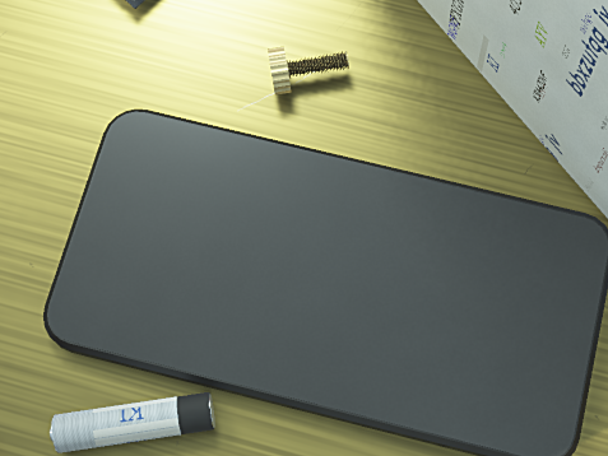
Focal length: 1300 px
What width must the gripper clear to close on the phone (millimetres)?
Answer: about 75mm
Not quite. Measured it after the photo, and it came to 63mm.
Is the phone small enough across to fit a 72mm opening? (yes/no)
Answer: yes
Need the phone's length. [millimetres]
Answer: about 130mm
